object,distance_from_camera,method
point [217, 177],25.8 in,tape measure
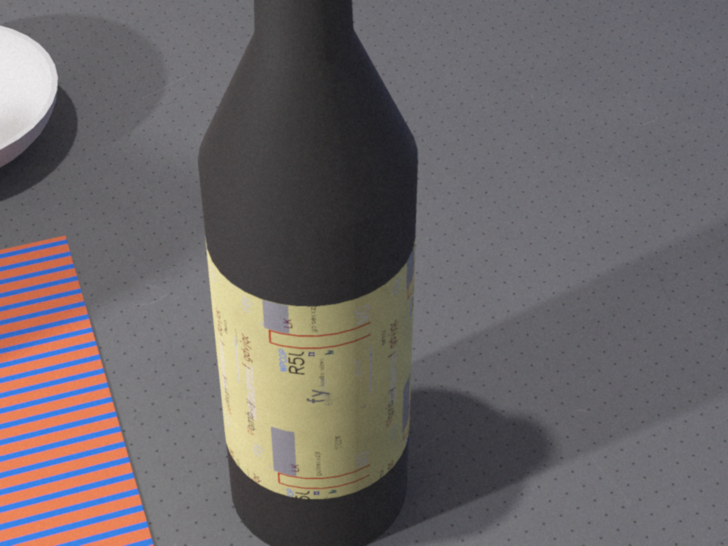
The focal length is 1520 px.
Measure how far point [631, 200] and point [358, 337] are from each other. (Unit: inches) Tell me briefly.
14.6 in

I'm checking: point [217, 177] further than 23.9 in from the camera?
yes

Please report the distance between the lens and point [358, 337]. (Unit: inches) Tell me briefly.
Depth: 27.5 in.

